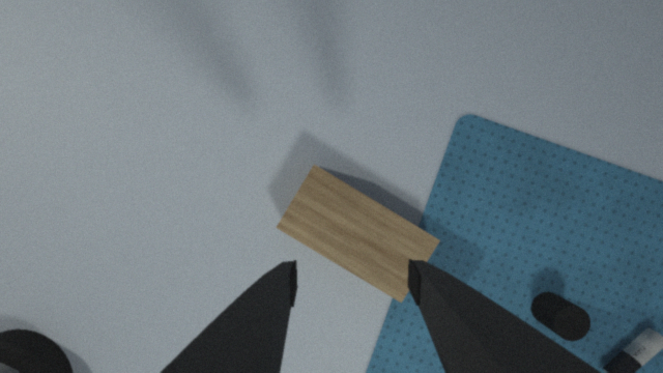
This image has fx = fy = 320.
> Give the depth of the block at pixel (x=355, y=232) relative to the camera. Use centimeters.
Roughly 22.8 centimetres from the viewpoint.
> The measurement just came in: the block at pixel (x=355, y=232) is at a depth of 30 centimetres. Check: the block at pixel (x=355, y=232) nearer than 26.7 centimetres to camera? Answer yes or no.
no
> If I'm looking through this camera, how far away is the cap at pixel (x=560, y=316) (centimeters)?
30.6 centimetres.
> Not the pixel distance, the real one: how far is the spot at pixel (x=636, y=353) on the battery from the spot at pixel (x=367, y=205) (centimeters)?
It comes to 32.6 centimetres.
